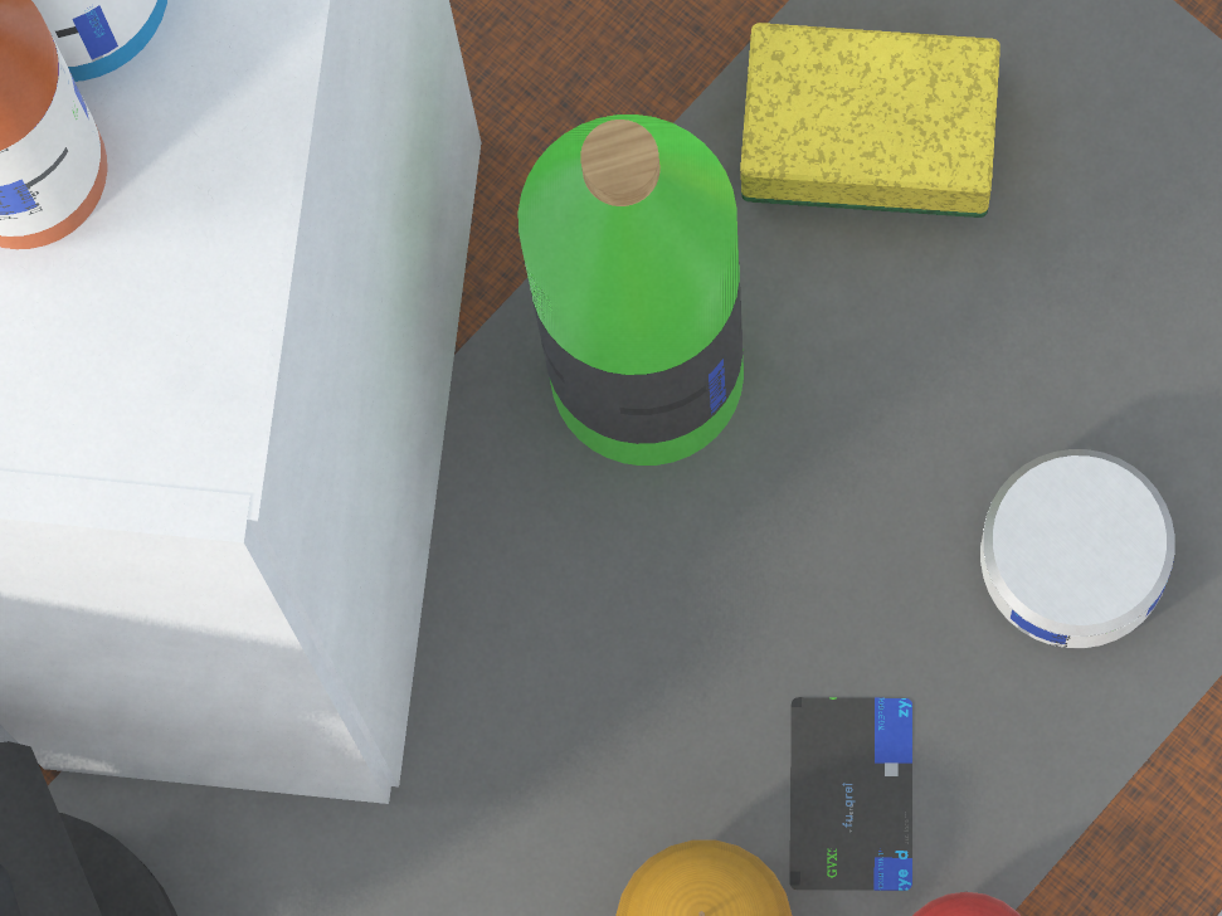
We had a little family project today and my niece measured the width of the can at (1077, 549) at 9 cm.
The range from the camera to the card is 200 cm.
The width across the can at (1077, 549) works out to 9 cm.
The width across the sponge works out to 12 cm.
